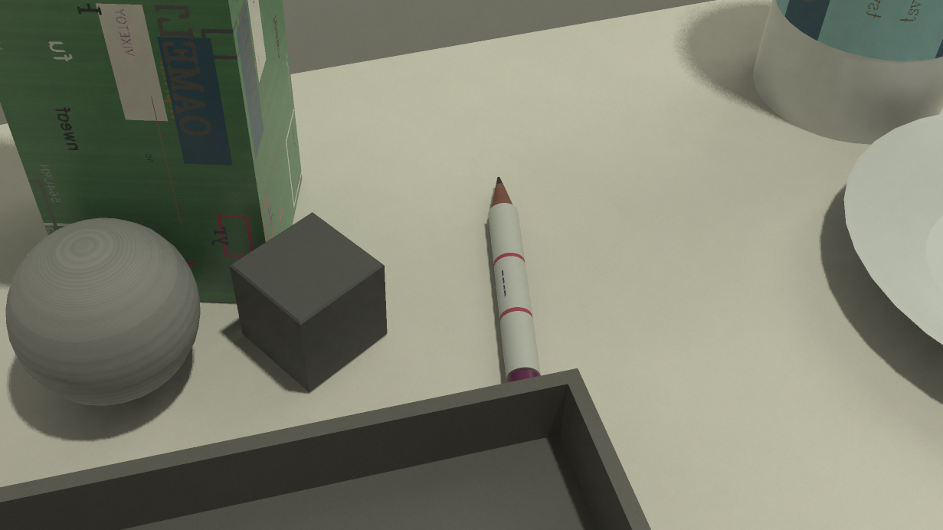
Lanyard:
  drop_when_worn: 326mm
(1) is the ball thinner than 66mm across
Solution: Yes.
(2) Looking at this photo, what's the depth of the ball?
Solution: Roughly 287mm.
